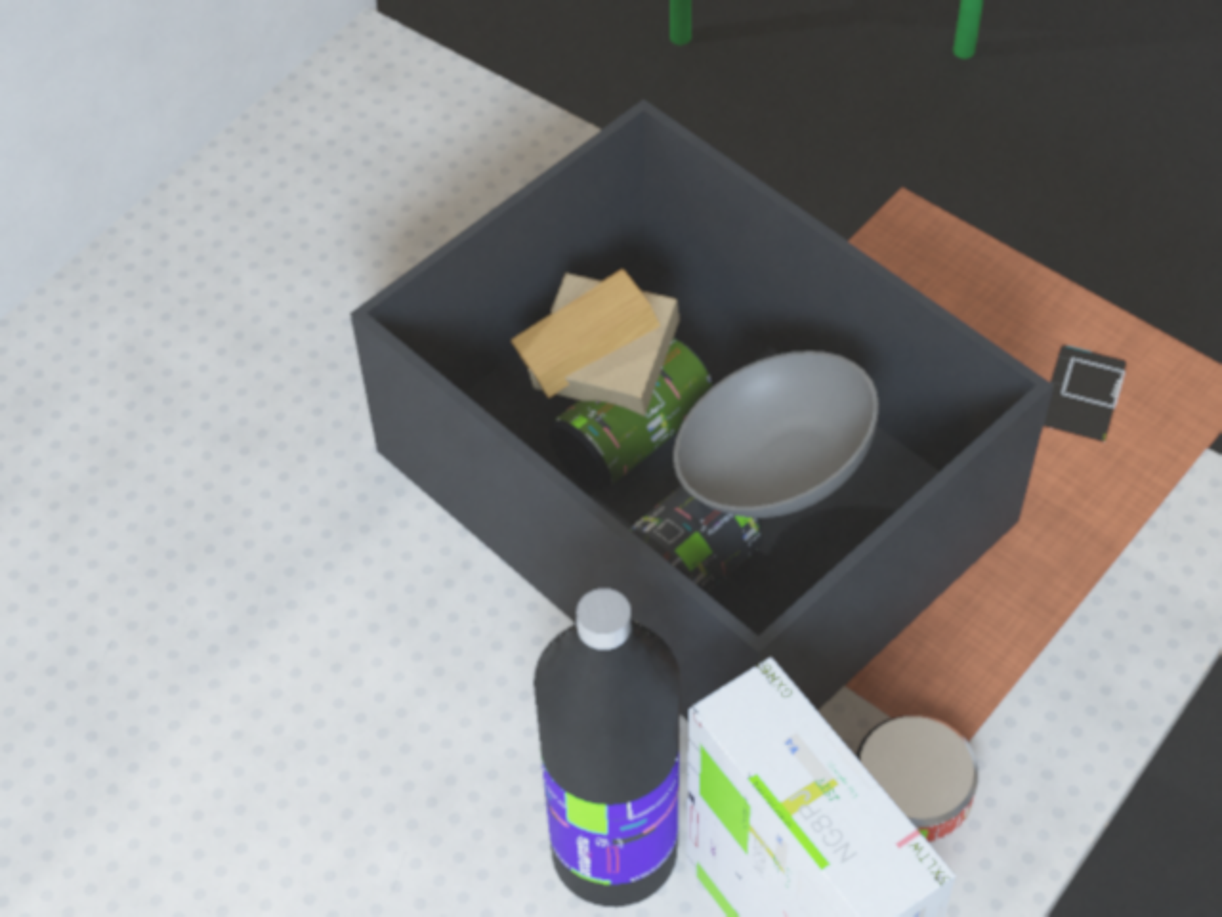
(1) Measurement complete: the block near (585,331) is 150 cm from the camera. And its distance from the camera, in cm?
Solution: 150
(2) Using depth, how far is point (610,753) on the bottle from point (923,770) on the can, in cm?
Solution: 28.9
